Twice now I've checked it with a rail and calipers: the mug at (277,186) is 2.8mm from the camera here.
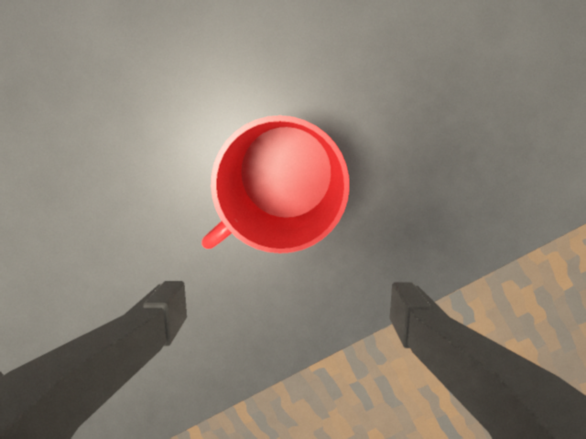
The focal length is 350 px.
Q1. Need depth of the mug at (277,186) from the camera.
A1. It looks closer to 323mm, so I'd double-check that 2.8mm.

